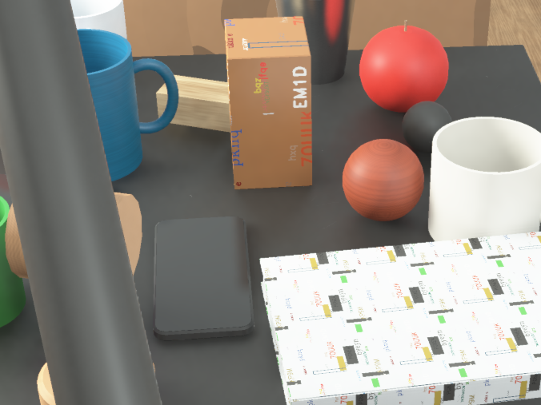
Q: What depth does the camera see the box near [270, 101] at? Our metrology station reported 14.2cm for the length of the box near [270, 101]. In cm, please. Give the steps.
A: Physical span = 14.2 cm, as given
Endpoints: (266, 18), (275, 187)
Span in the image = √((275 - 266)² + (187 - 18)²) = 169 px
Focal length ≈ 1240 px
Depth = focal length × physical span / span in the image = 1240 × 14.2 / 169 = 104.2 cm
